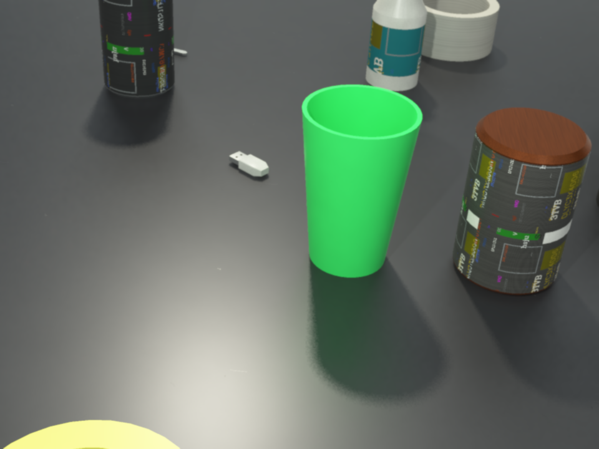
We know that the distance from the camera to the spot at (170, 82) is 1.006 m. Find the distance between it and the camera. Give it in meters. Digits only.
1.006
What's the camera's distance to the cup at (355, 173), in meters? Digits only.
0.675
